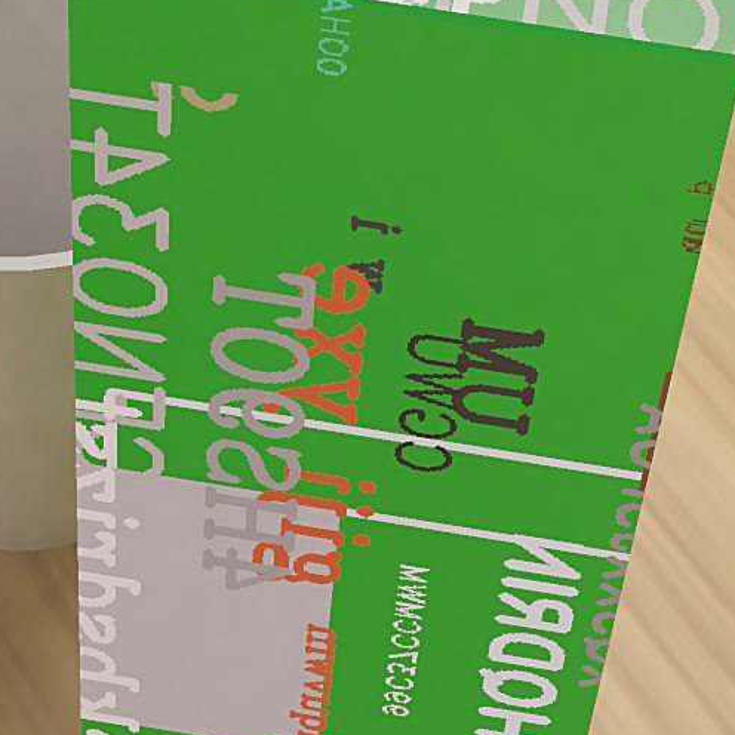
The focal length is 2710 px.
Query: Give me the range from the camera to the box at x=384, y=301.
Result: 304 millimetres
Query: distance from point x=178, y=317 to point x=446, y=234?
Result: 36 millimetres
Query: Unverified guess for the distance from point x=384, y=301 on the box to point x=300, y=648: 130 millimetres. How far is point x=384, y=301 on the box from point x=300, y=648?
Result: 68 millimetres
